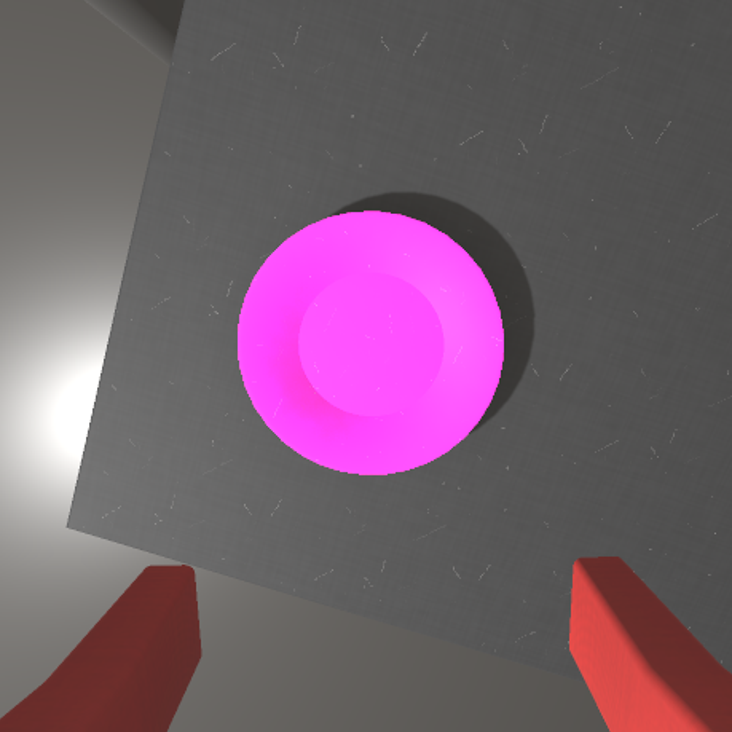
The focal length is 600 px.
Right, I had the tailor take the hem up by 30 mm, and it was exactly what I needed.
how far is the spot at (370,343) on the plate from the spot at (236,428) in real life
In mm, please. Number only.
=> 112
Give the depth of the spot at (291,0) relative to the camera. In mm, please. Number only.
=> 364
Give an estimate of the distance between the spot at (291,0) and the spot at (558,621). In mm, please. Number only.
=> 455
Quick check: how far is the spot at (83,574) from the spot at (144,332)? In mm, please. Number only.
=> 1163
